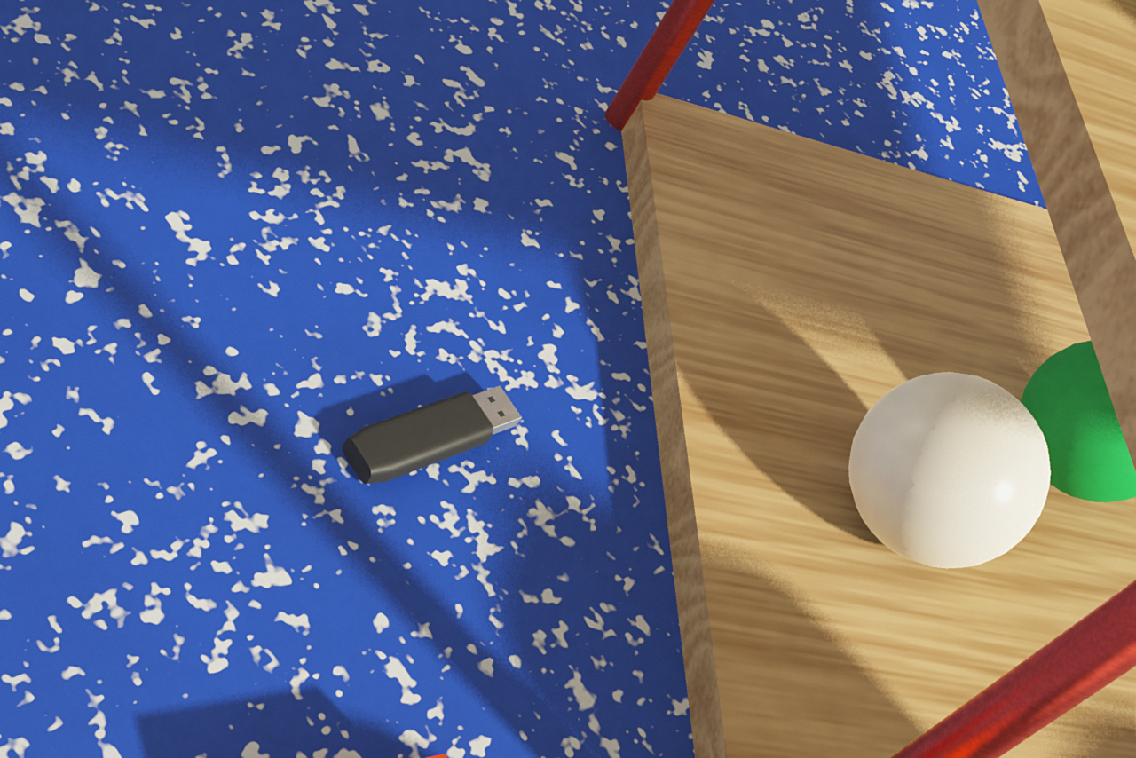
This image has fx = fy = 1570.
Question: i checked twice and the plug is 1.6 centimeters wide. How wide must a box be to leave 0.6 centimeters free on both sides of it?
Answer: 2.8 centimeters

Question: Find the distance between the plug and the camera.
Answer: ~43 centimeters

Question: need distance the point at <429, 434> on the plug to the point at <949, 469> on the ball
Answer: ~14.2 centimeters

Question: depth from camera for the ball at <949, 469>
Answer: ~42.8 centimeters

